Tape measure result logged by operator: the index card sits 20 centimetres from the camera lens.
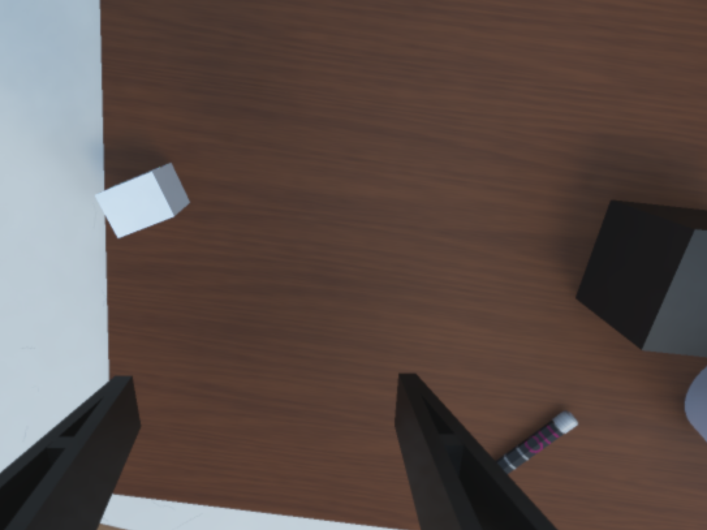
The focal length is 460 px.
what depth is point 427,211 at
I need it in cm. 22.8 centimetres
